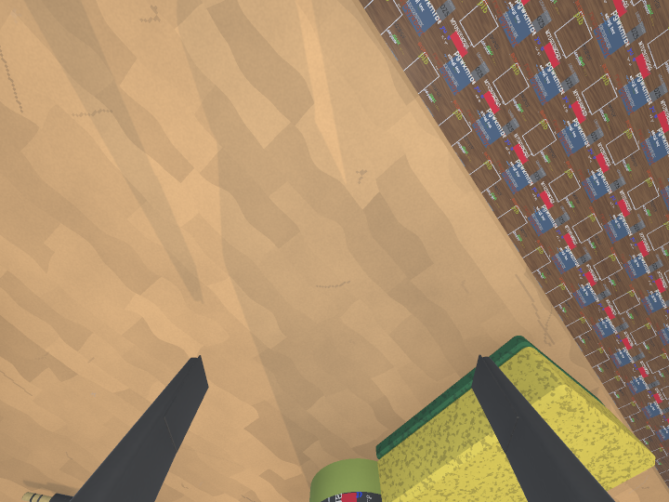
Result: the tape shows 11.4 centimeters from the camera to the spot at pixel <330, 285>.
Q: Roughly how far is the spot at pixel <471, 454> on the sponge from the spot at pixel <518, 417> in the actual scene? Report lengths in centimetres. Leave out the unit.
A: 3.8
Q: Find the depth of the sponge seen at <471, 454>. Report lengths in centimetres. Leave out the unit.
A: 10.7
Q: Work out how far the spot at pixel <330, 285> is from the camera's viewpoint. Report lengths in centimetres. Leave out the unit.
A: 11.4
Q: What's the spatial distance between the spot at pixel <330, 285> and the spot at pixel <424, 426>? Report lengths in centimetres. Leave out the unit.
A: 7.7
